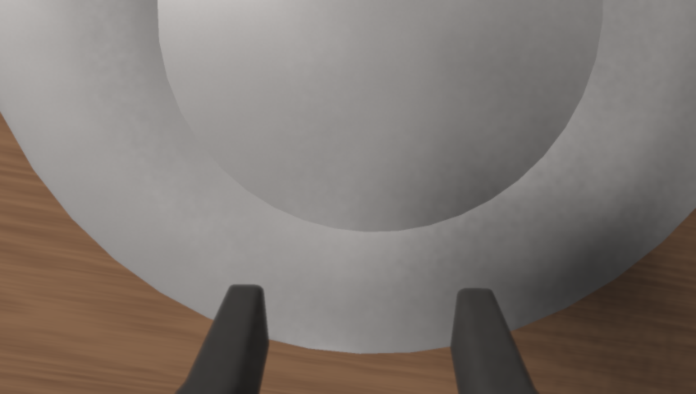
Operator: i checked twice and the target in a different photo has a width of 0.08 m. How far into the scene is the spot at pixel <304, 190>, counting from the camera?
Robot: About 0.23 m.
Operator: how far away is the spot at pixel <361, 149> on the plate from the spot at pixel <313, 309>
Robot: ~0.076 m
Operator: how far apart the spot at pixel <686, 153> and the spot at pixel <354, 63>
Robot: It's about 0.126 m.
